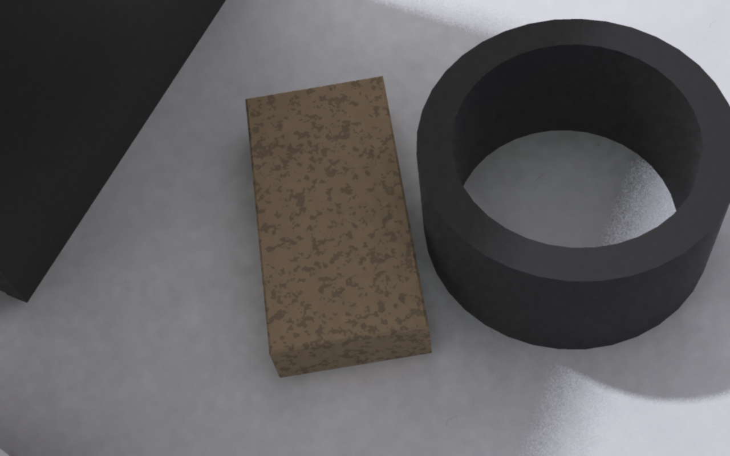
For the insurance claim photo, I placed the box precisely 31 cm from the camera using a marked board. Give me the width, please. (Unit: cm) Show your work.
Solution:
Distance ≈ 31.0 cm (given)
Edges: (258, 239), (408, 214)
Size in pixels = √((408 - 258)² + (239 - 214)²) = 152 px
Focal length ≈ 1040 px
Physical size = distance · size in pixels / focal length = 31.0 · 152 / 1040 = 4.5 cm
